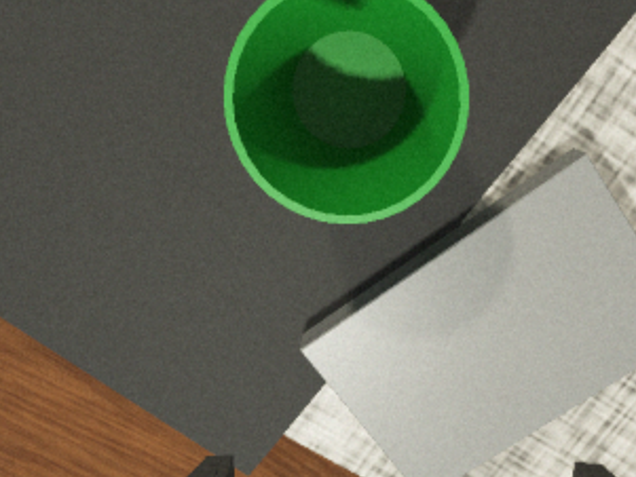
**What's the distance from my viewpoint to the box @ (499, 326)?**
Estimated at 342 millimeters.

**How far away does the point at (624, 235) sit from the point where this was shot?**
It's about 328 millimeters away.

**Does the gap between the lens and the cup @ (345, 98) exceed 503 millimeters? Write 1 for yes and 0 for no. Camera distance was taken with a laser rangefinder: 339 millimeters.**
0

